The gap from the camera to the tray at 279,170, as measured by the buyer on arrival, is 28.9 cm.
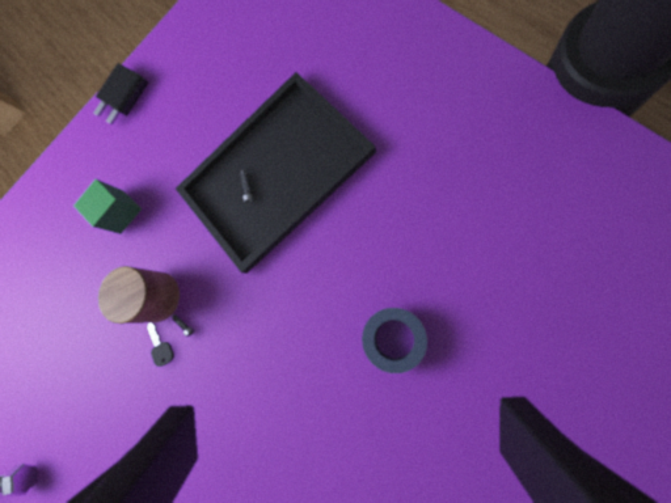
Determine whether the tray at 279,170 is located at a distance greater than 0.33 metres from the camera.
no

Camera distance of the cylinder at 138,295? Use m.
approximately 0.257 metres

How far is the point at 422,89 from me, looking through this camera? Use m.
approximately 0.277 metres

